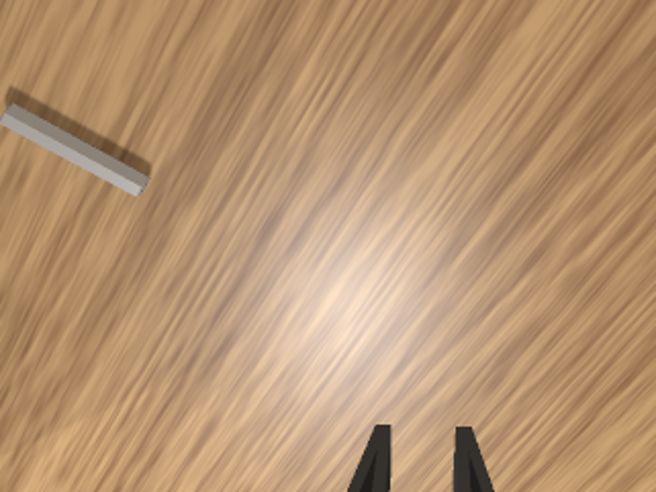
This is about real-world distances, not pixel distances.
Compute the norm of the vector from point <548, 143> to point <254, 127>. 0.101 m.
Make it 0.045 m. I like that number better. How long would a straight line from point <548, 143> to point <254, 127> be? 0.101 m.
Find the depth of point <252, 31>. 0.228 m.
